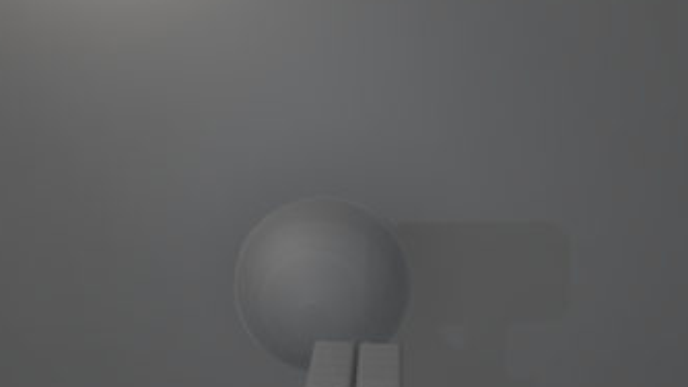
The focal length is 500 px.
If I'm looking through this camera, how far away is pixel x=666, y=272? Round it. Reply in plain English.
Estimated at 21 centimeters.

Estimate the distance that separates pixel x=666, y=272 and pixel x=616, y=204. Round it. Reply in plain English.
That's roughly 5 centimeters.

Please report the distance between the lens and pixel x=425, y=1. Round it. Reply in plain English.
Around 21 centimeters.

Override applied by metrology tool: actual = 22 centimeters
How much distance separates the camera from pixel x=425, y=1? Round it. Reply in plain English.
22 centimeters, as you mentioned.

